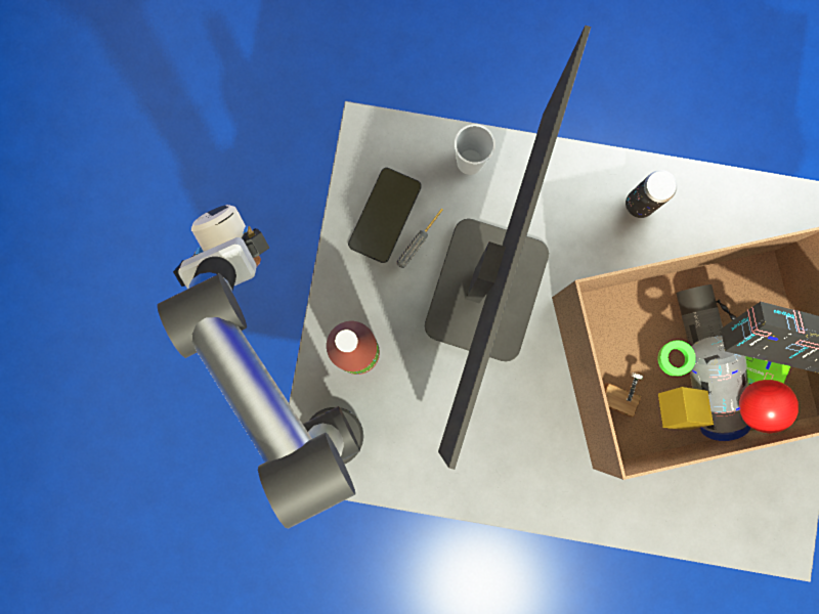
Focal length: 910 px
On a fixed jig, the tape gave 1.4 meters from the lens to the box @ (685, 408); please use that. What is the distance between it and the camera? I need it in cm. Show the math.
Distance = 140.0 cm (your figure)
There's nothing to calculate: the depth is 140.0 cm.
